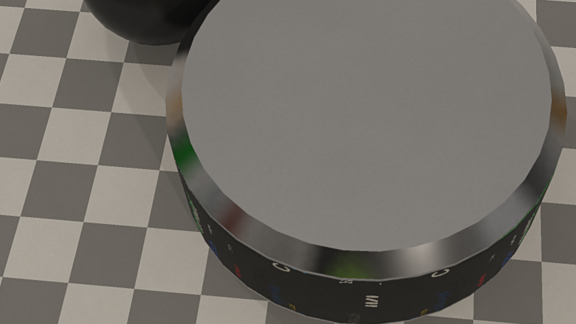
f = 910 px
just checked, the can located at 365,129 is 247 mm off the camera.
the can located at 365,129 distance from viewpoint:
247 mm.
